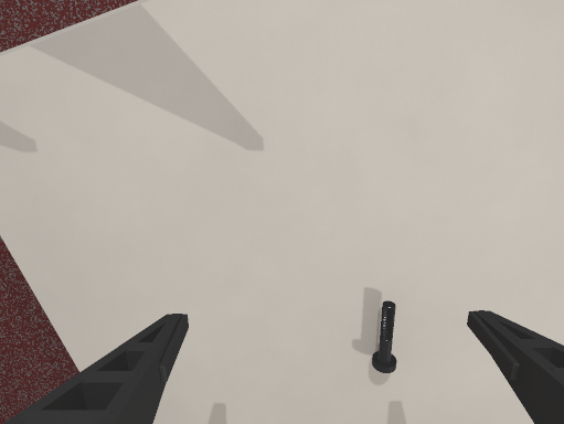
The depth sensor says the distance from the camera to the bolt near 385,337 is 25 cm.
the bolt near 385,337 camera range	25 cm
